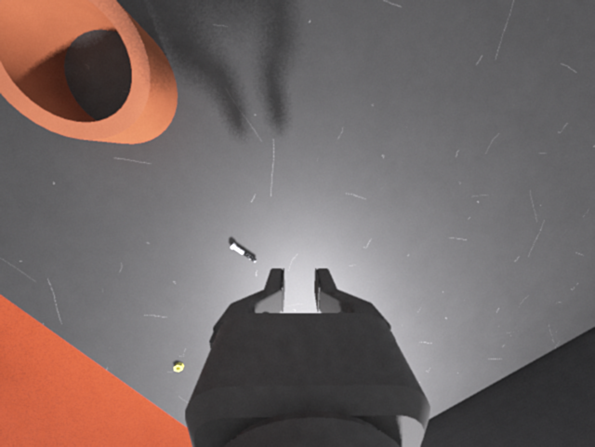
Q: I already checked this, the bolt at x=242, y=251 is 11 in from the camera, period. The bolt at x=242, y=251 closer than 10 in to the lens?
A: No
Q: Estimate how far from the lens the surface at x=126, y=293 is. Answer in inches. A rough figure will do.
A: 11 in
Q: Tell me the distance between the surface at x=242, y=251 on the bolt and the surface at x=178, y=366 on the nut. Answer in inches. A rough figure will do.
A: 9 in
